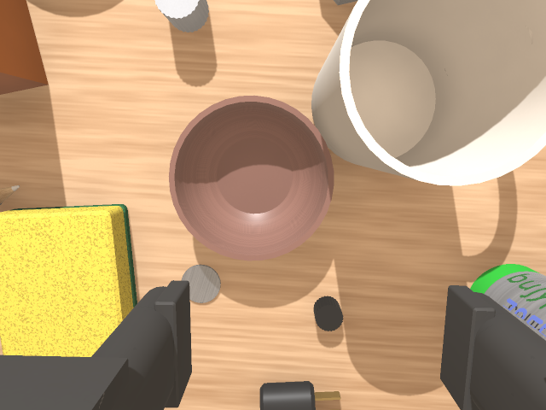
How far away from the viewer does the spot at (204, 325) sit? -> 10.1 inches
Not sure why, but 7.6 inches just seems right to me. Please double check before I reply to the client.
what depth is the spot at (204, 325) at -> 10.1 inches
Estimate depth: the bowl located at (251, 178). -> 9.3 inches
